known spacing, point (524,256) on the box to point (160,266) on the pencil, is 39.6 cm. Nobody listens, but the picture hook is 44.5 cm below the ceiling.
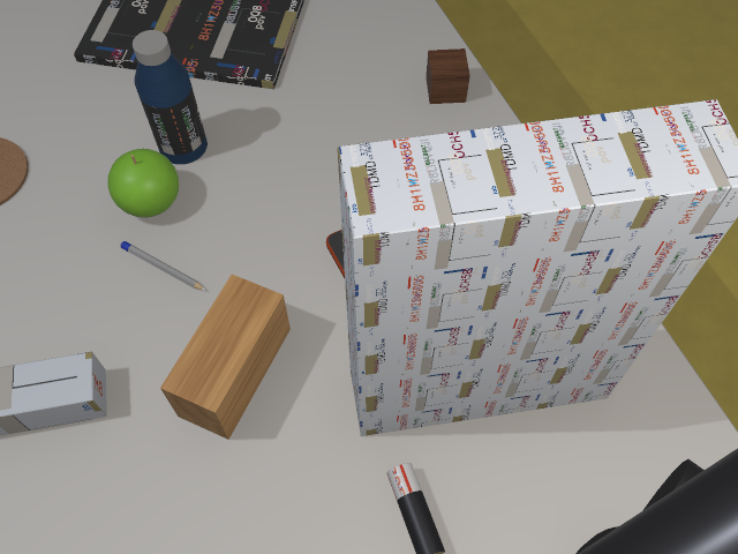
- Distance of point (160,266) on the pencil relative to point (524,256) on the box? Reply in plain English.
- The Euclidean distance from point (524,256) on the box to point (160,266) on the pencil measures 39.6 cm.
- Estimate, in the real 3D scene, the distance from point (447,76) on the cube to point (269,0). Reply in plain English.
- From point (447,76) on the cube to point (269,0) it is 24.3 cm.
